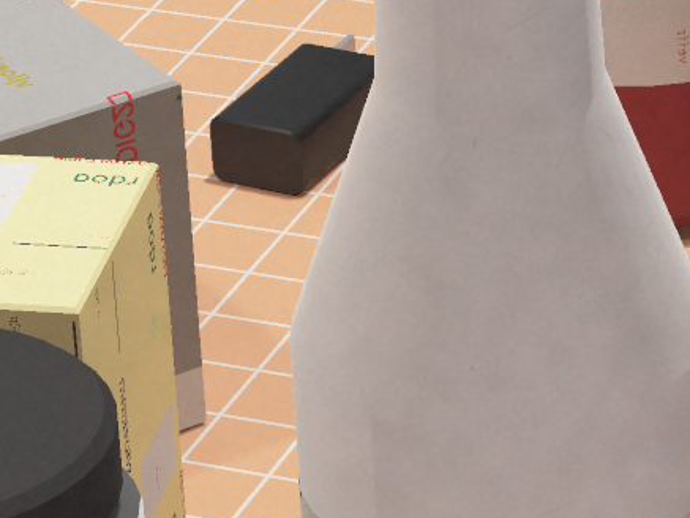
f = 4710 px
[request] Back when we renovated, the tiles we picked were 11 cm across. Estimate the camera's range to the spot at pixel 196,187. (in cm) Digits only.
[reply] 101.5
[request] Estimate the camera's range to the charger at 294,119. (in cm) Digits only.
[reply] 100.6
